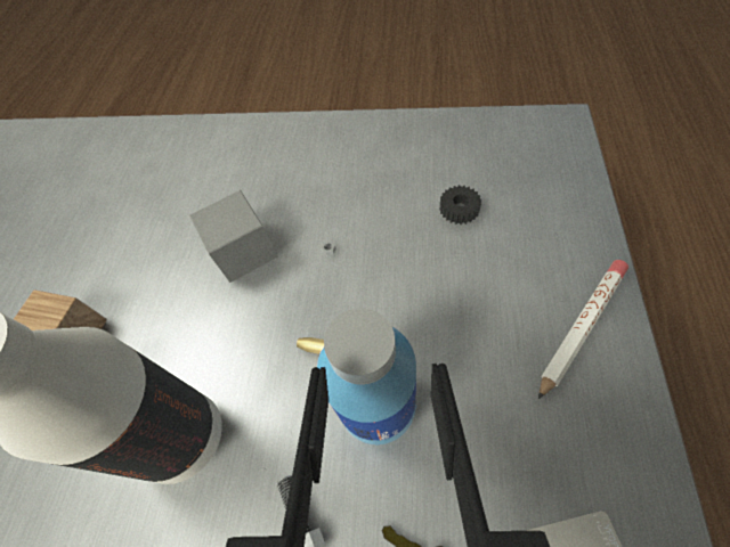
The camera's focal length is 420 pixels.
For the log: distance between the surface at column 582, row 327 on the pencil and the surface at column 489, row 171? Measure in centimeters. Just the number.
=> 15.4
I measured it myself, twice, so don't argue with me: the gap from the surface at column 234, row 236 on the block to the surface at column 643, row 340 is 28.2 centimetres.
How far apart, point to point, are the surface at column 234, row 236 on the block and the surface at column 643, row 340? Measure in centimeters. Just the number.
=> 28.2
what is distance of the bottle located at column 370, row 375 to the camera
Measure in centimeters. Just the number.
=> 17.3
